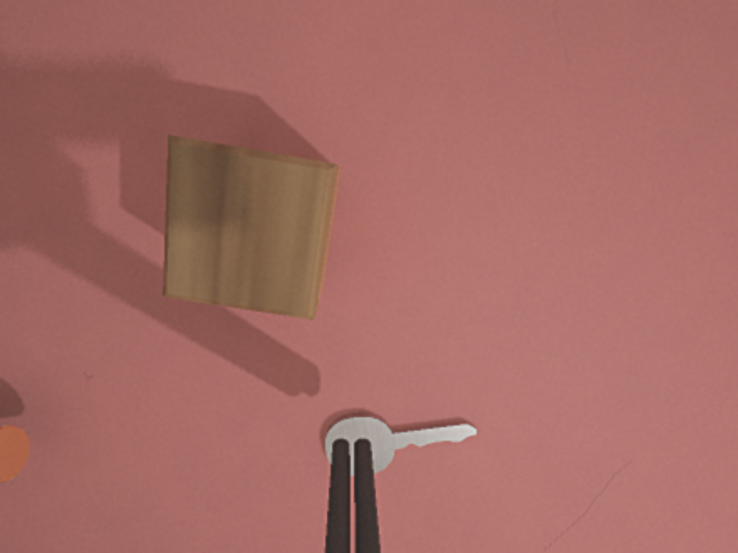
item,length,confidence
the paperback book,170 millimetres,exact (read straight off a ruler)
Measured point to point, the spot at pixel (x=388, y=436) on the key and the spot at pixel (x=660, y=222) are 105 millimetres apart.
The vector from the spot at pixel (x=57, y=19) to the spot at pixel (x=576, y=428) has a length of 194 millimetres.
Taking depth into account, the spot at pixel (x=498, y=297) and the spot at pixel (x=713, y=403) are 85 millimetres apart.
